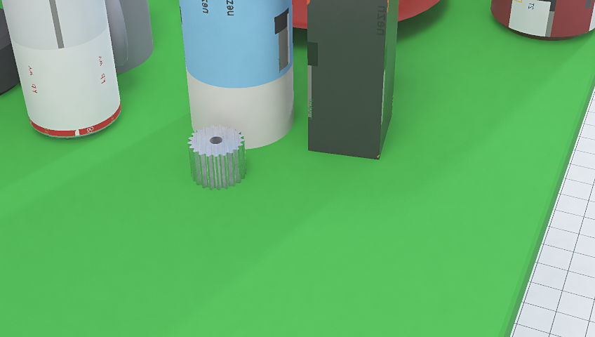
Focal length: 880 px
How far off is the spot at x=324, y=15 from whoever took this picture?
17.3 in.
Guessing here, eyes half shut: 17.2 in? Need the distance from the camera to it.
17.3 in.
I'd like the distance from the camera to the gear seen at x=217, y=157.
17.8 in.
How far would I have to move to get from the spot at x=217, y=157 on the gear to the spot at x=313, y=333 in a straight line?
4.5 in.
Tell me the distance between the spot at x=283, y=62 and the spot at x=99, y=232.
5.2 in.
